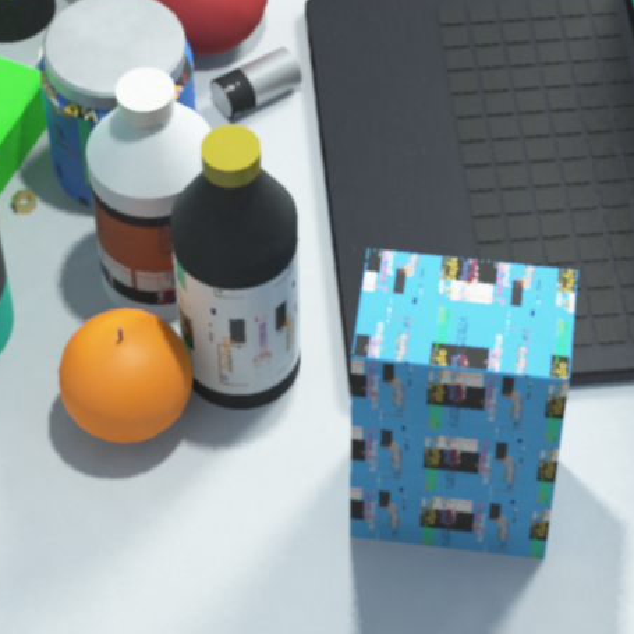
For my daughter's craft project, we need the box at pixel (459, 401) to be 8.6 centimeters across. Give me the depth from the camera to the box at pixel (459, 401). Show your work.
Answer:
True size ≈ 10.1 cm
Opposite edges: (352, 393), (564, 415)
Apparent size = √((564 - 352)² + (415 - 393)²) = 213 px
Focal length ≈ 2290 px
Depth = focal length × true size / apparent size = 2290 × 10.1 / 213 = 108.6 cm
